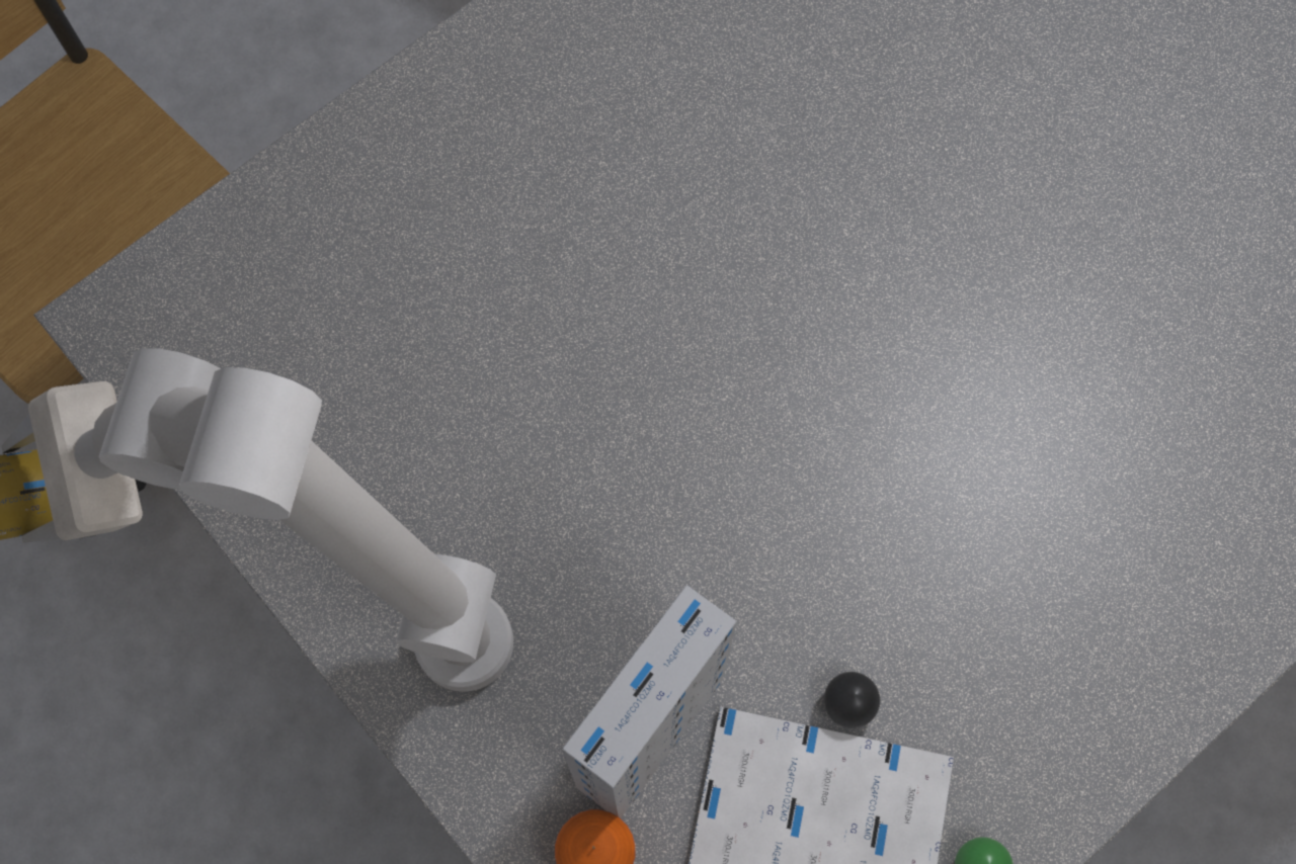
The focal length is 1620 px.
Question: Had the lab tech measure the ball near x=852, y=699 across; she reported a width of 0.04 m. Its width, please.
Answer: 0.04 m

